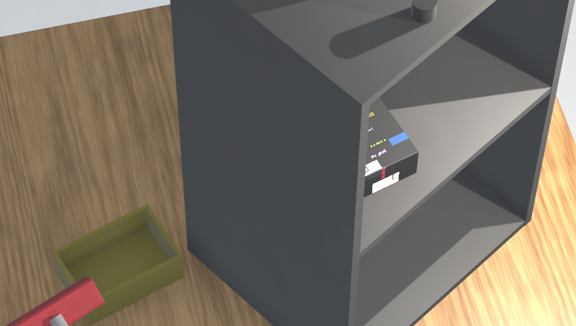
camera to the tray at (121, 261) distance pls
2.16 m.
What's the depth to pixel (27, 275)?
2.15 m.
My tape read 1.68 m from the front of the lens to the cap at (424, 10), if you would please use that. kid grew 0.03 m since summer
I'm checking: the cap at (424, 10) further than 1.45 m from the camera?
Yes.
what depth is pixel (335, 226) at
1.84 m.
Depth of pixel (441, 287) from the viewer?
2.13 m.
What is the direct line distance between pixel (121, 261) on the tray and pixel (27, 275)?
0.1 m.
